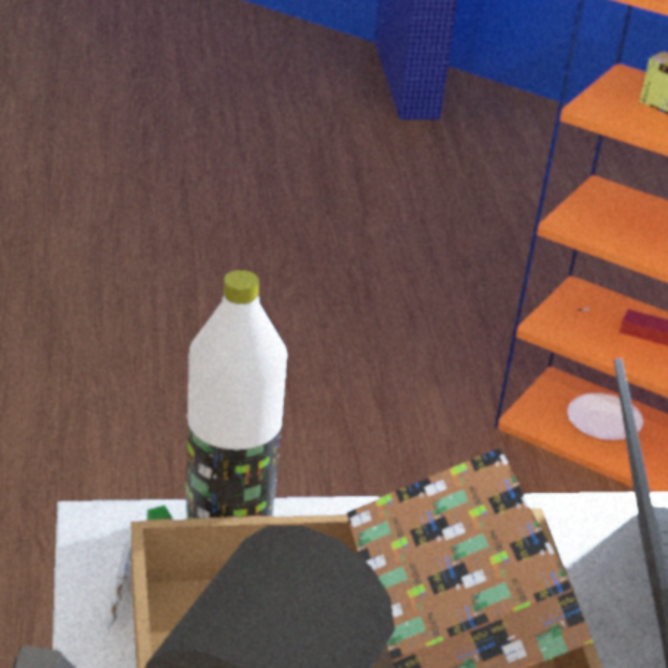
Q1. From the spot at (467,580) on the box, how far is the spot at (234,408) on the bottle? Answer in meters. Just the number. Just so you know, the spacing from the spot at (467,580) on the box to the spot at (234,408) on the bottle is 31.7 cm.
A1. 0.317

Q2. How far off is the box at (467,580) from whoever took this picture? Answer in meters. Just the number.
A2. 1.474

